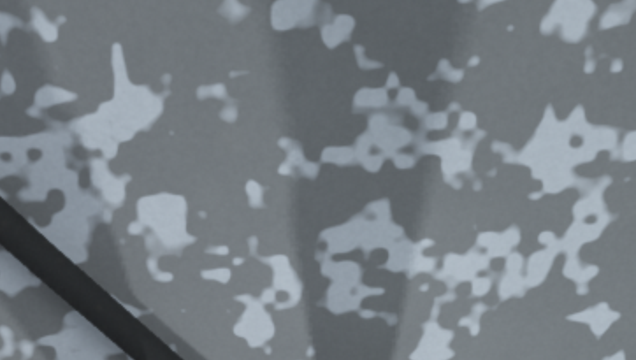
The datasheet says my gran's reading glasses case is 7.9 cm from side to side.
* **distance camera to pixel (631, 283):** 13.3 cm.
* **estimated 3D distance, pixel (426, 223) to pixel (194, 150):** 3.3 cm.
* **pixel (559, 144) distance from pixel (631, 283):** 2.5 cm.
